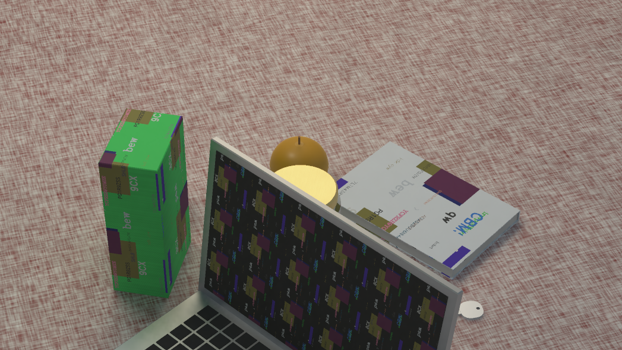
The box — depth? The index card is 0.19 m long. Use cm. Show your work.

Actual size ≈ 20.0 cm
Edges: (138, 110), (150, 295)
Size in the image = sqrt((150 - 138)^2 + (295 - 110)^2) = 185 px
Focal length ≈ 1360 px
Distance from the camera = focal length * actual size / size in the image = 1360 * 20.0 / 185 = 147.0 cm
